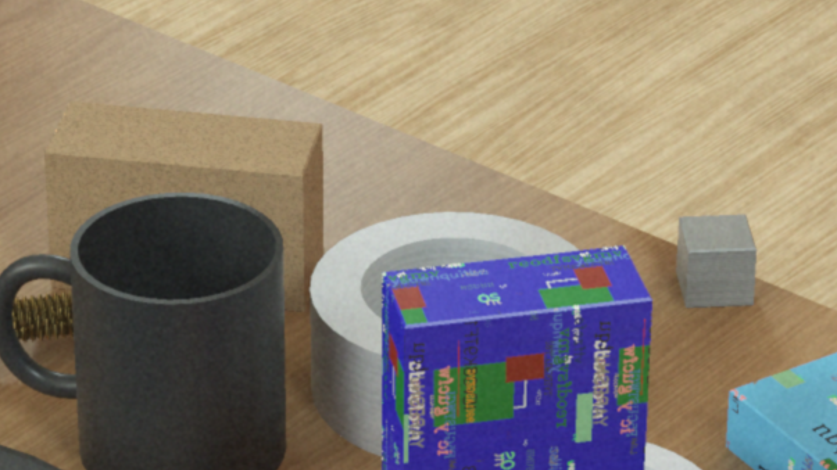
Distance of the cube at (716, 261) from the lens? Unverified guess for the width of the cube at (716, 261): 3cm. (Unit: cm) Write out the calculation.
Actual size ≈ 3.3 cm
Edges: (676, 261), (755, 261)
Size in the image = 755 - 676 = 79 px
Focal length ≈ 3860 px
Depth = focal length · actual size / size in the image = 3860 · 3.3 / 79 = 161.2 cm
